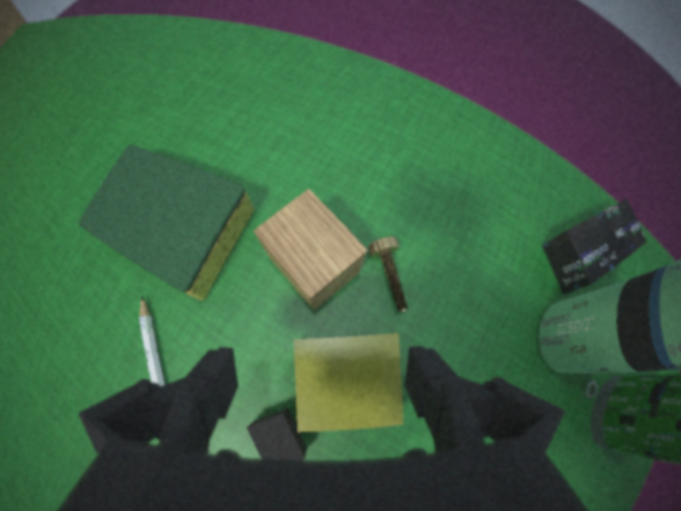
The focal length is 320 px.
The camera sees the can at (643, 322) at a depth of 10 cm.
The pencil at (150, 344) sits 17.6 cm from the camera.
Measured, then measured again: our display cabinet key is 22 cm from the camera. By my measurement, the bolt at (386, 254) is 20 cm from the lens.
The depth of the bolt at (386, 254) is 20 cm.
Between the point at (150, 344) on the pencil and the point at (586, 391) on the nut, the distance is 32.4 cm.
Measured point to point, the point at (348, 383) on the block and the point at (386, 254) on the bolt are 8.3 cm apart.
